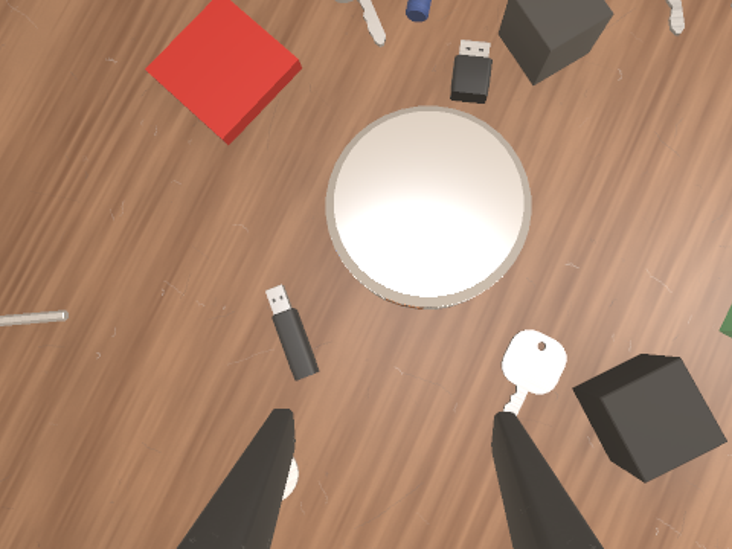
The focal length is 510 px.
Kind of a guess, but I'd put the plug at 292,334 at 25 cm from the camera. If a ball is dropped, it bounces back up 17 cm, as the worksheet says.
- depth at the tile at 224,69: 25 cm
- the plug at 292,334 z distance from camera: 23 cm
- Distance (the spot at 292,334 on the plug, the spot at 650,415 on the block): 15 cm
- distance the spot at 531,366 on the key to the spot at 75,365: 21 cm
